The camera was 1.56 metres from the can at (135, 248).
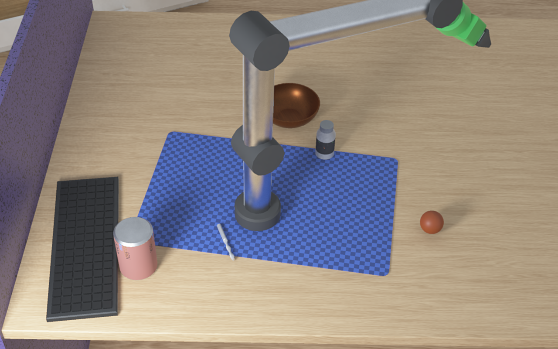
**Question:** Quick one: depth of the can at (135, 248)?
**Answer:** Based on your figure, 1.56 metres.

